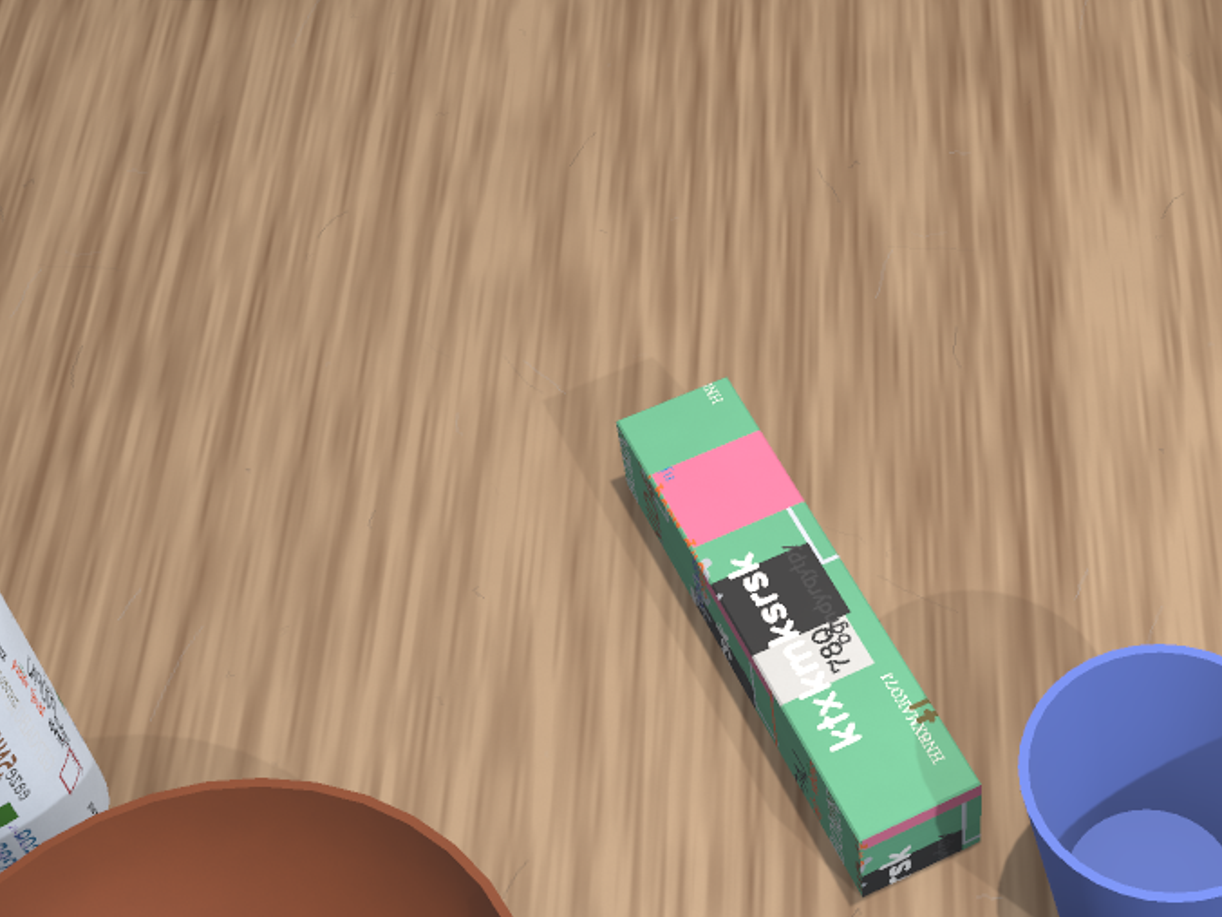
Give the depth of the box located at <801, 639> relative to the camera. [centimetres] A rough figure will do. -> 77 cm
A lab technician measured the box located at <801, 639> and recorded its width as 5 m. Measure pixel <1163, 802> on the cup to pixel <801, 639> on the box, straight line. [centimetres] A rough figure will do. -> 13 cm
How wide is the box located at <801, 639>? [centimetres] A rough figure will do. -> 5 m can't be right. It looks like about 5 cm.
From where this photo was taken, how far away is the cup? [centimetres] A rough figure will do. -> 76 cm
